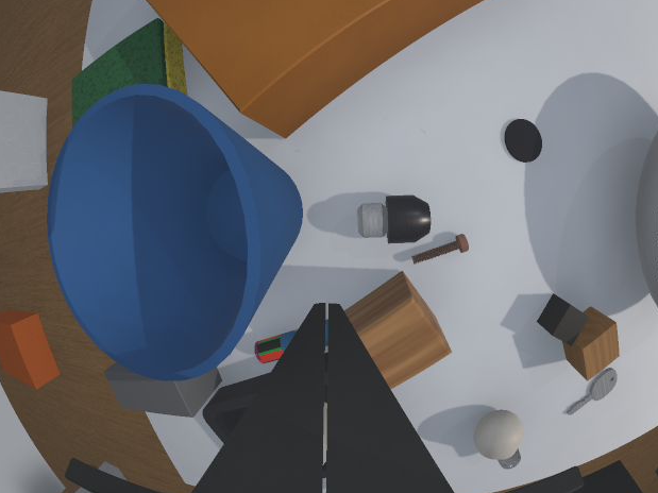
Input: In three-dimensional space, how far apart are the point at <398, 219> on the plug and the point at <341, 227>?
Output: Approx. 36 millimeters
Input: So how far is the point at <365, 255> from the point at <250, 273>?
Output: Approx. 102 millimeters
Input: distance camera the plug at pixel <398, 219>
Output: Approx. 132 millimeters
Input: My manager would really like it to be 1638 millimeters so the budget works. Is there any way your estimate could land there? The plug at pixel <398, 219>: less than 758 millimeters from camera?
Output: Yep
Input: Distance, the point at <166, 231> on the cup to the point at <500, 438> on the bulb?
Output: Approx. 221 millimeters
